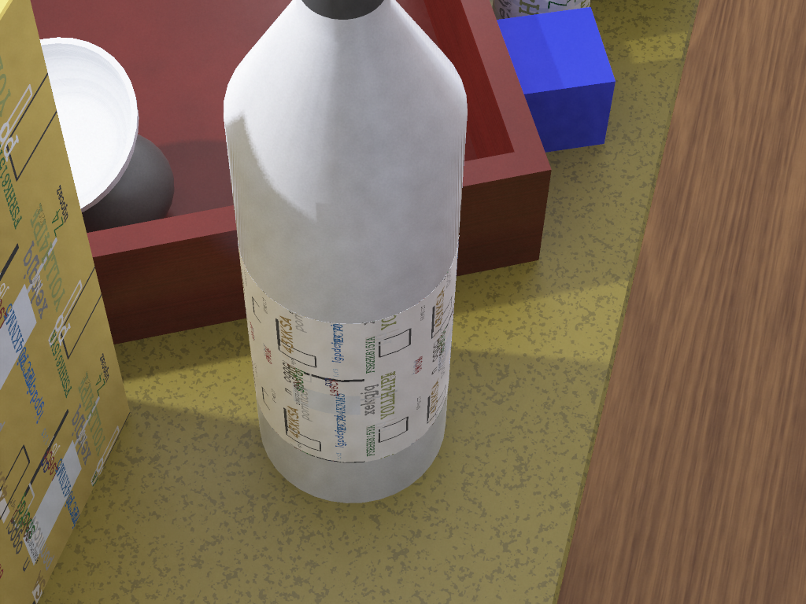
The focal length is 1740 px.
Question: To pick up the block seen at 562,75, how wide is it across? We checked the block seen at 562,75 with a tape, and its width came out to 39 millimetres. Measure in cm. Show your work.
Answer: Physical size ≈ 3.9 cm (given)
There's nothing to calculate: the width is 3.9 cm.
